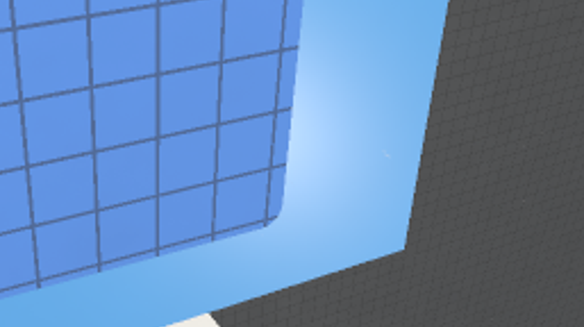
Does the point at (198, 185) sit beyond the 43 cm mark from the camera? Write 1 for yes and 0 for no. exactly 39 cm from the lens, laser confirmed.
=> 0
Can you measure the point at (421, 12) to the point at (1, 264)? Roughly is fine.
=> Straight-line distance, the point at (421, 12) to the point at (1, 264): 22 cm.
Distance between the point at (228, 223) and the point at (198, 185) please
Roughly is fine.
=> The distance from the point at (228, 223) to the point at (198, 185) is 3 cm.
